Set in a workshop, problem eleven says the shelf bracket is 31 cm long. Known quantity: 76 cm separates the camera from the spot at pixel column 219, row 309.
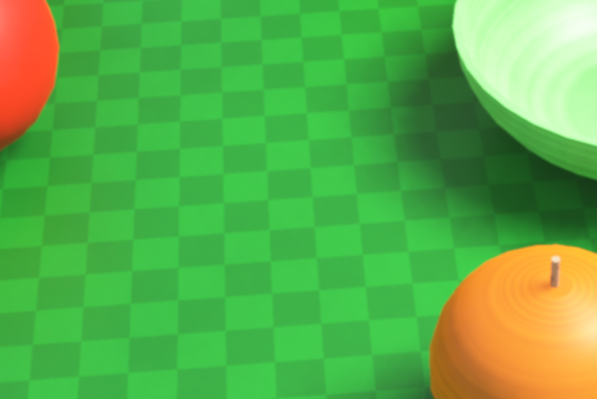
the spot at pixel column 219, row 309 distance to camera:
76 cm
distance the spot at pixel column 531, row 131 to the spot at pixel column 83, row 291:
20 cm
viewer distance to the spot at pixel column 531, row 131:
76 cm
